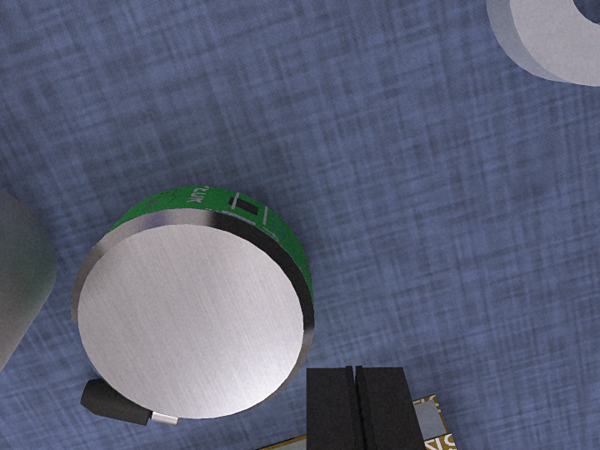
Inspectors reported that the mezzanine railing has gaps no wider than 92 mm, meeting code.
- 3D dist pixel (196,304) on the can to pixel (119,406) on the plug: 74 mm
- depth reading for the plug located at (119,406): 205 mm
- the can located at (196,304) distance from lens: 166 mm
